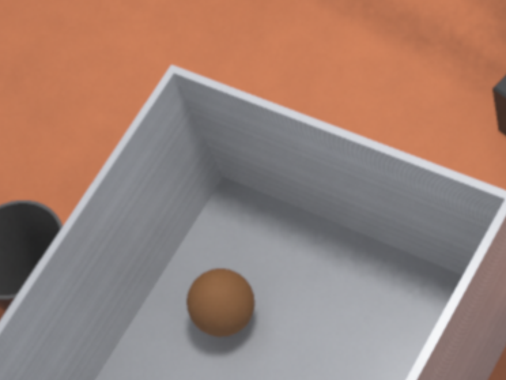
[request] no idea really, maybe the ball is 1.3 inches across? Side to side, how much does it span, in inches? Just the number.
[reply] 2.1
